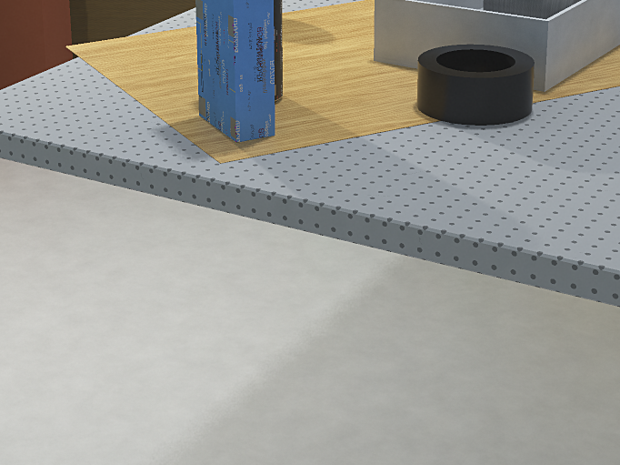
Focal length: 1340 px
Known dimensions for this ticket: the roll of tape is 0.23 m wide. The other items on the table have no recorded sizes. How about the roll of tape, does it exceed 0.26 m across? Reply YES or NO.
NO
